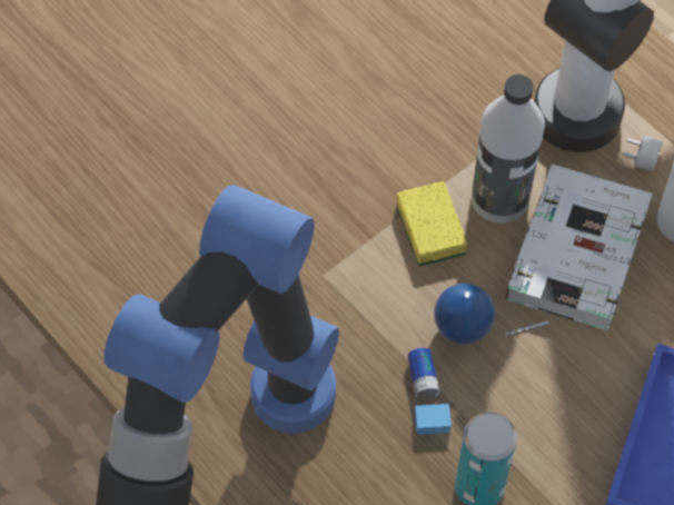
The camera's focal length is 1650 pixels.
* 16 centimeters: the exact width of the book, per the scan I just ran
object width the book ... 16 centimeters.
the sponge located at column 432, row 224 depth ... 255 centimeters.
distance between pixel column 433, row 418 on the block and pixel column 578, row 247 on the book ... 36 centimeters.
